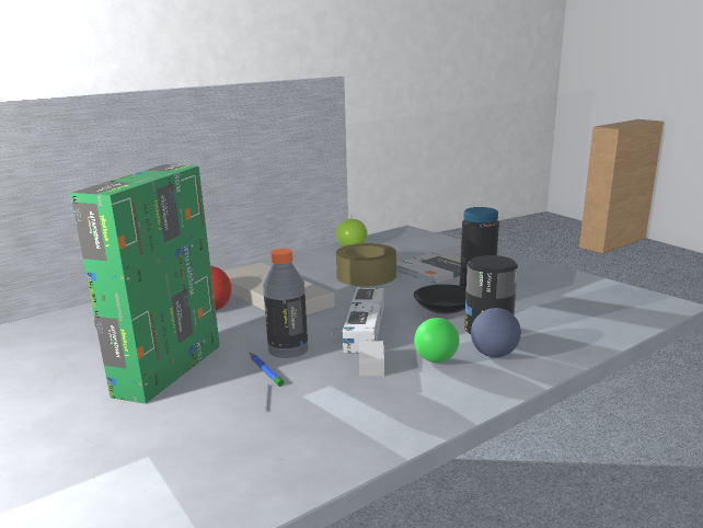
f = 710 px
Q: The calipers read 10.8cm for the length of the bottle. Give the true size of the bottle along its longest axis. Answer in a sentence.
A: It's 10.8cm.
